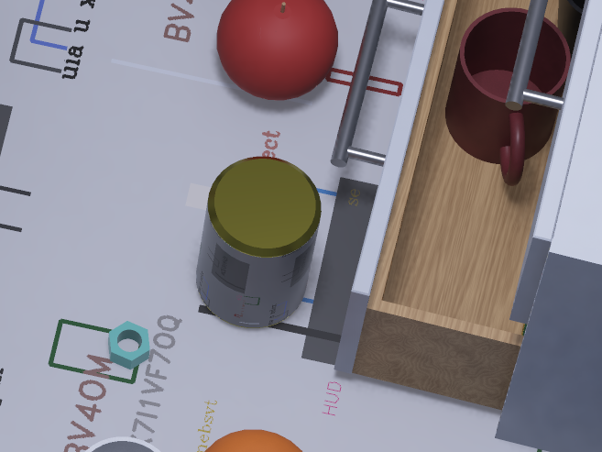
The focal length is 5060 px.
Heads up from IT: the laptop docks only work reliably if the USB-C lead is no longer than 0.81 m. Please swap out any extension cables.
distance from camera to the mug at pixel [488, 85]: 3.44 m
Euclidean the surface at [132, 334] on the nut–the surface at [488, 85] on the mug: 0.31 m
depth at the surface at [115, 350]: 3.32 m
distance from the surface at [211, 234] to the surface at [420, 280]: 0.17 m
